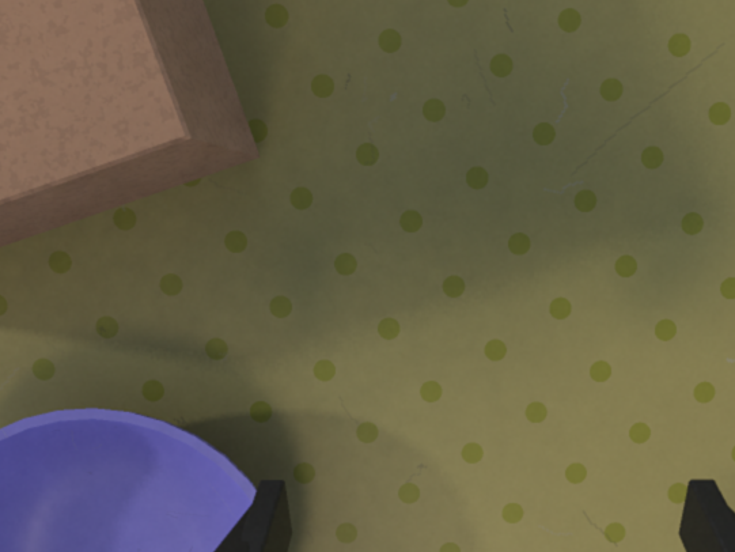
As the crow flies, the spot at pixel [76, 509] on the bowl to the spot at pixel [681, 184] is 22 cm.
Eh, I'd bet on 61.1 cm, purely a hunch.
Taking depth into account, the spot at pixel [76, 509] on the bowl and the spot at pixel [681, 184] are 22 cm apart.
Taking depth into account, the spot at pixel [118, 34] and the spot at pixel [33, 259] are 10.2 cm apart.
